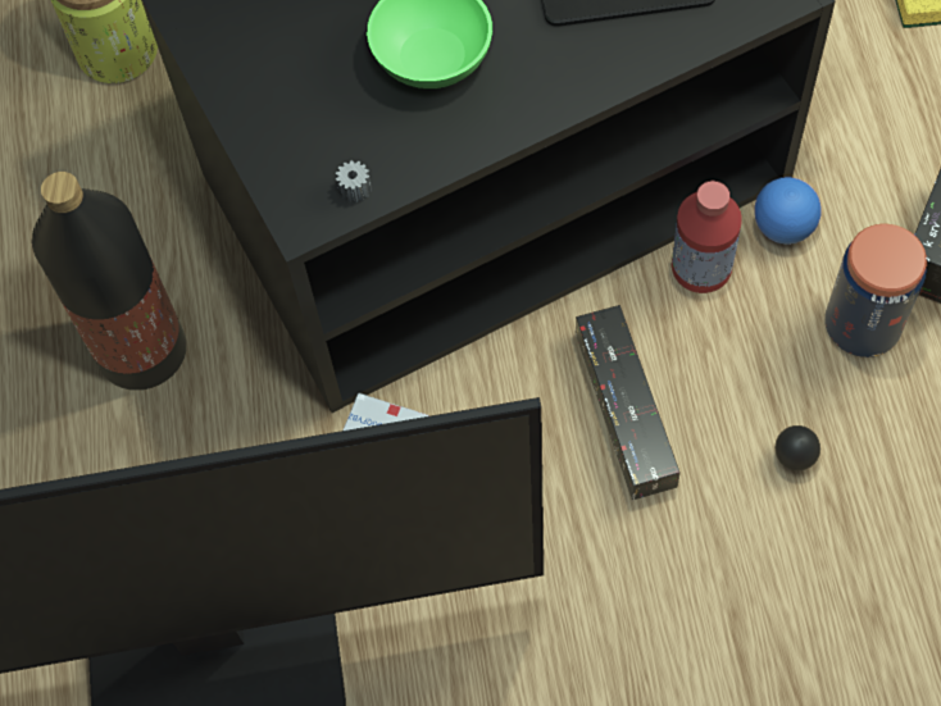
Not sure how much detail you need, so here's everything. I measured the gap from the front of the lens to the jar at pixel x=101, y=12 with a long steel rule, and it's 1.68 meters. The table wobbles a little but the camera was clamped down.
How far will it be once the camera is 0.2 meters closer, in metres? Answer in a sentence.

Going by the figure you gave, it's 1.48 meters.

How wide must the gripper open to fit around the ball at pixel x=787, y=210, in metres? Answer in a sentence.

The width across the ball at pixel x=787, y=210 works out to 0.06 meters.

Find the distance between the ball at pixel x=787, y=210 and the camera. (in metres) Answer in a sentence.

Relative to the camera, the ball at pixel x=787, y=210 sits at a depth of 1.64 meters.

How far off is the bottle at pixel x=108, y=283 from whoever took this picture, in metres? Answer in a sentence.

Relative to the camera, the bottle at pixel x=108, y=283 sits at a depth of 1.43 meters.

